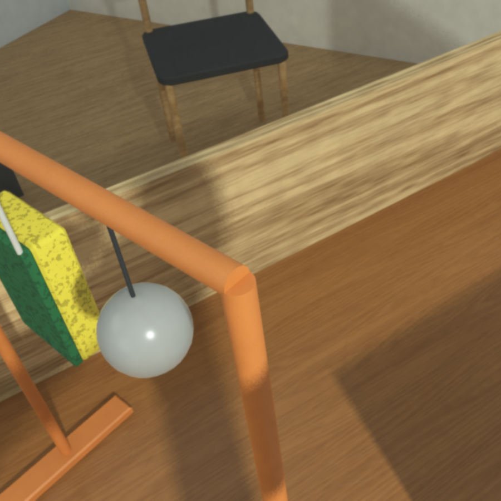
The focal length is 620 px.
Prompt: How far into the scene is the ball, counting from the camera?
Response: 259 millimetres.

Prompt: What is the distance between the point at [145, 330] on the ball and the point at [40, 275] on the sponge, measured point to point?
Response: 130 millimetres.

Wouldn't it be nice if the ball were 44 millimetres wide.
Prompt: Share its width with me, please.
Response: 41 millimetres.

